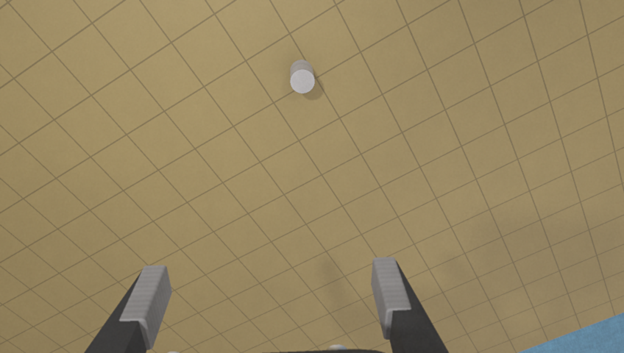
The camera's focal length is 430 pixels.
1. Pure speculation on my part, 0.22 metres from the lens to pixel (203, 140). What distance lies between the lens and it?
0.356 metres, roughly.
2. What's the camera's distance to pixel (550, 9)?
The depth is 0.317 metres.
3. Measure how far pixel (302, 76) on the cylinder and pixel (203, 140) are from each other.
Looks like 0.106 metres.
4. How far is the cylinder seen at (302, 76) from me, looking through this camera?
0.306 metres from the camera.
